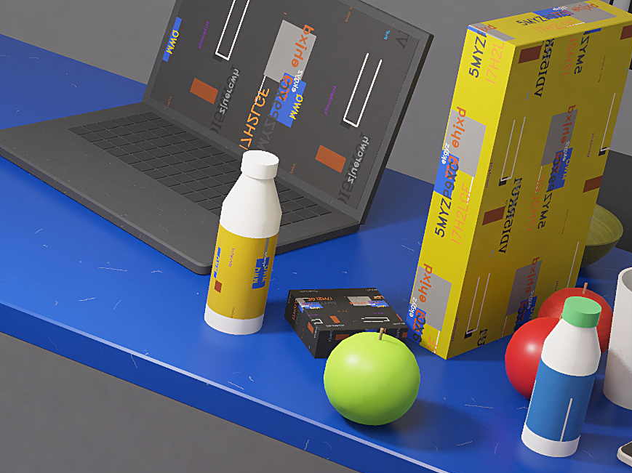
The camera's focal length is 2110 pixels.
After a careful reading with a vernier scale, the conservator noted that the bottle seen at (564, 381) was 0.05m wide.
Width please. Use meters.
Based on your figure, 0.05m.
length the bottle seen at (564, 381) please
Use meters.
0.15m end to end.
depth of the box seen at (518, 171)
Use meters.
The camera is 1.94m from the box seen at (518, 171).
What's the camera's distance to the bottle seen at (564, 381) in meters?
1.83m from the camera.
